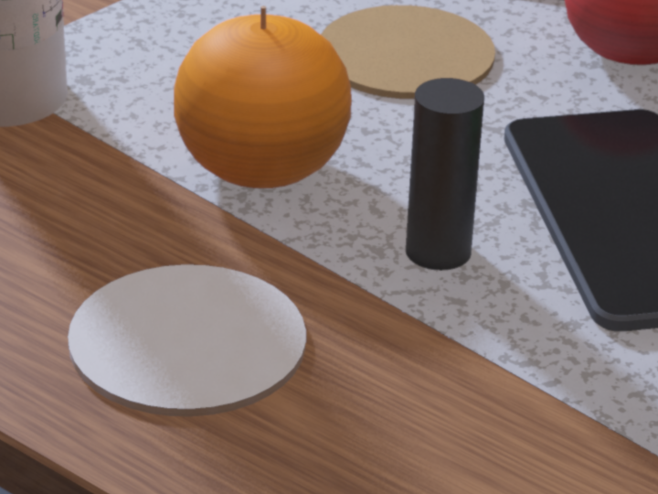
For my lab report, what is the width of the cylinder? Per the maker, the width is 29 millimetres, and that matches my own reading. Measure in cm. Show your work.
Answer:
True size = 2.9 cm, as given
No estimate is needed, so the answer is 2.9 cm.
